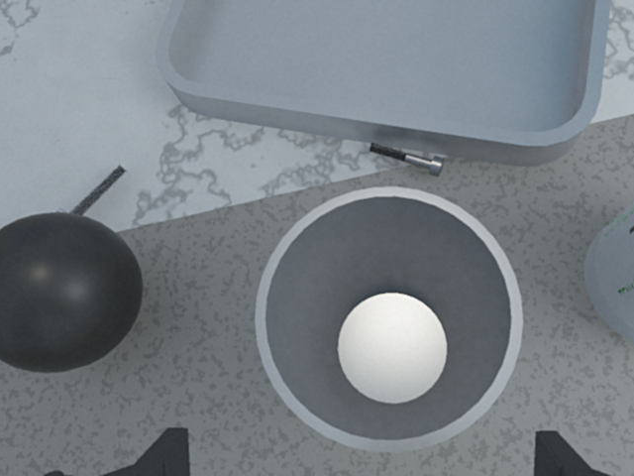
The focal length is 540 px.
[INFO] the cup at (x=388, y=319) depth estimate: 24 cm
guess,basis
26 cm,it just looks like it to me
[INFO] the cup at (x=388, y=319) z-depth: 24 cm
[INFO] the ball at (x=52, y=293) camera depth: 20 cm
